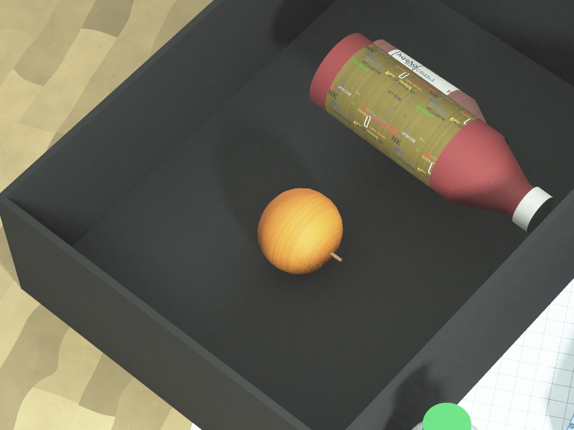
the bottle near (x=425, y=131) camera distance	149 cm
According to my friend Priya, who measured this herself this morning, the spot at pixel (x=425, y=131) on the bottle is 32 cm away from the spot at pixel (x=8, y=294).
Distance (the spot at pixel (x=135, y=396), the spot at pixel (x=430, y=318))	21 cm
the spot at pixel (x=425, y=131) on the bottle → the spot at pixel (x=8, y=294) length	32 cm
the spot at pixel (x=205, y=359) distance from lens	135 cm
